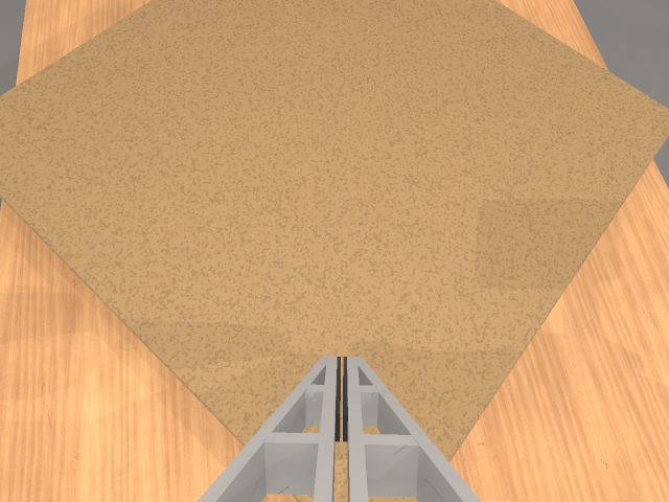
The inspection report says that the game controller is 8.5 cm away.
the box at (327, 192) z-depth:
17.9 cm.
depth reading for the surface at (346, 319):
16 cm.
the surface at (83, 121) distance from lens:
18.4 cm.
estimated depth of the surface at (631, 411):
18.7 cm.
